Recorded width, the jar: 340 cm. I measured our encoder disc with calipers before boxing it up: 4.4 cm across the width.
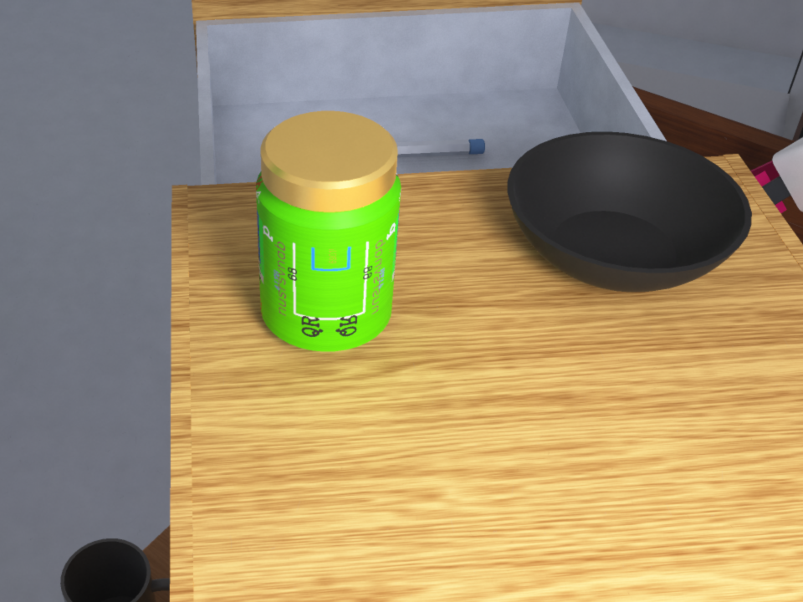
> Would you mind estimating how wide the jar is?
I think there's been a mix-up: it looks like 5.8 cm, not 340 cm.
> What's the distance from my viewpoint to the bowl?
53.7 cm
